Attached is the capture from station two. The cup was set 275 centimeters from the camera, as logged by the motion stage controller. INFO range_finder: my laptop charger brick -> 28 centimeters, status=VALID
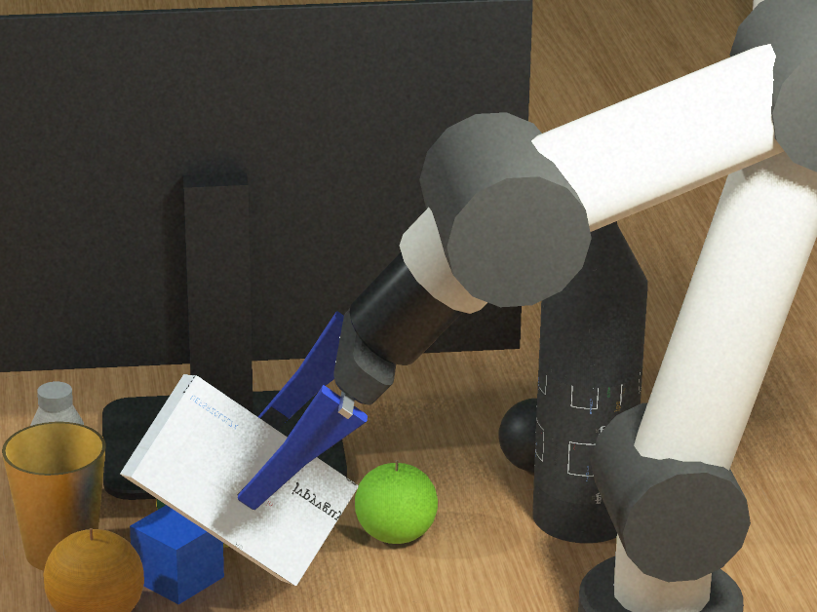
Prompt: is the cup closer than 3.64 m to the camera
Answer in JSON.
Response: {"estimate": true}

